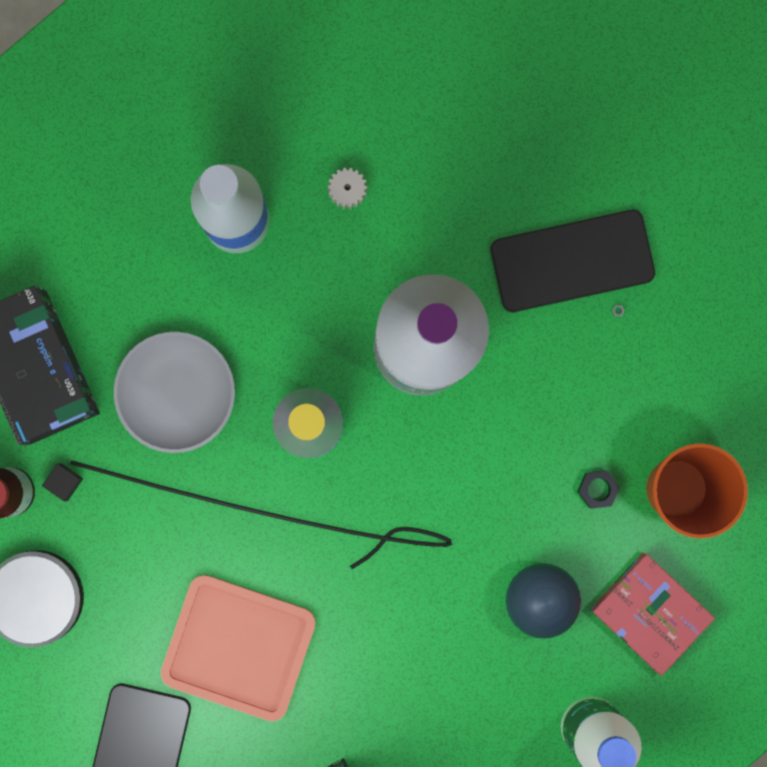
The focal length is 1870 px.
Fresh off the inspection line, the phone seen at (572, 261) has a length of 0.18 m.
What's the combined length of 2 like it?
0.36 m.

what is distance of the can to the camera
~2.13 m.

